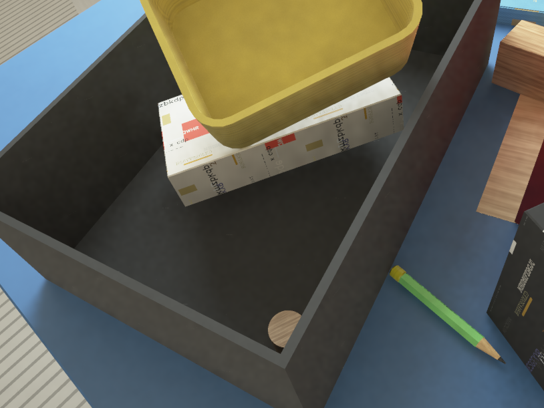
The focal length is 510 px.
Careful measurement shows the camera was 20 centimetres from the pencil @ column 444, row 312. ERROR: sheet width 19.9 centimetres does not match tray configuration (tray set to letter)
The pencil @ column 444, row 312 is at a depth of 20 centimetres.
